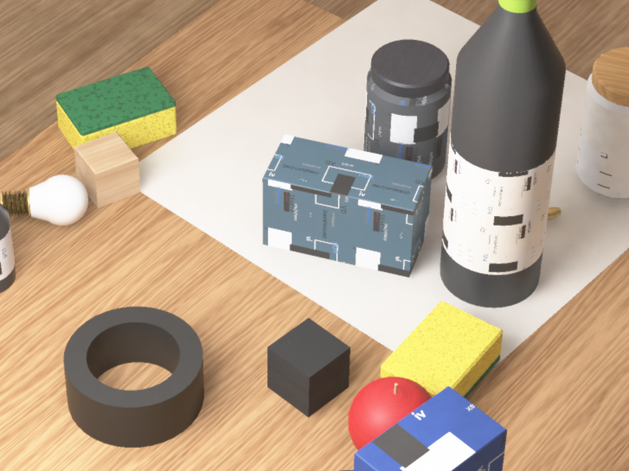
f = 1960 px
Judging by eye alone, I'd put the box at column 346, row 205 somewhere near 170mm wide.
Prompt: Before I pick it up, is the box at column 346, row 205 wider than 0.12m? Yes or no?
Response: No

